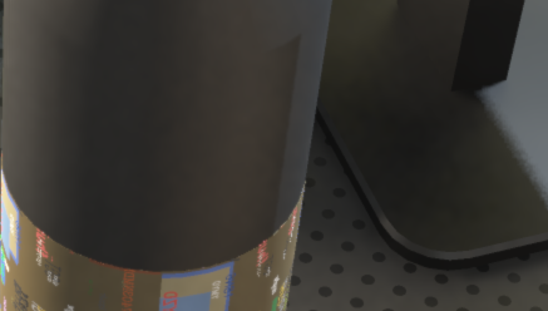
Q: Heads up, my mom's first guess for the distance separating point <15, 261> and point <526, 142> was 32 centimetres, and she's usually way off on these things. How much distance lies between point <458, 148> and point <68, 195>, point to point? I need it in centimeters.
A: 29.4 centimetres
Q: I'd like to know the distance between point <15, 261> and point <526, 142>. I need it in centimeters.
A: 29 centimetres
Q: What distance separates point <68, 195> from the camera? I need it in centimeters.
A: 60.5 centimetres
